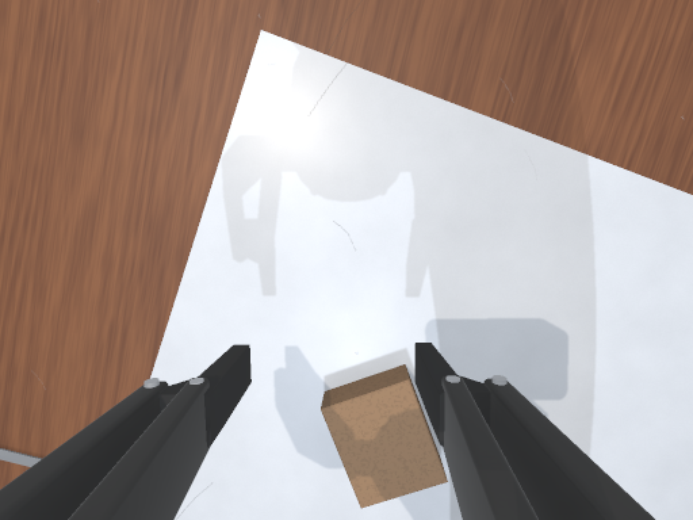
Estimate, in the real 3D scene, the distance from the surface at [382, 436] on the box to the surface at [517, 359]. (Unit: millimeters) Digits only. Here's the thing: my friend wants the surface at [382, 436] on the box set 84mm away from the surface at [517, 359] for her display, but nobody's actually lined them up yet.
92
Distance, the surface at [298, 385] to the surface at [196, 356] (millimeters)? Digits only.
65
